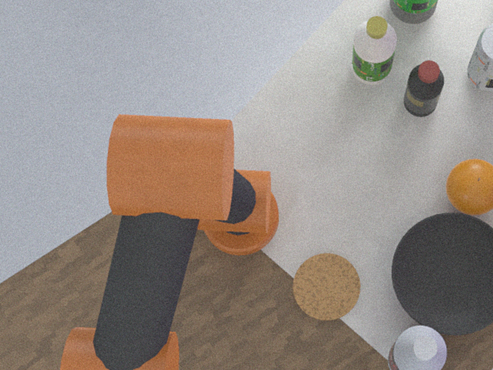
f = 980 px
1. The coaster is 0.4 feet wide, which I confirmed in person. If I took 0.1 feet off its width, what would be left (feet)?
0.3
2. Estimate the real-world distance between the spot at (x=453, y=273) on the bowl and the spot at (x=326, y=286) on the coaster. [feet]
0.8
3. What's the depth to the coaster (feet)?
5.9
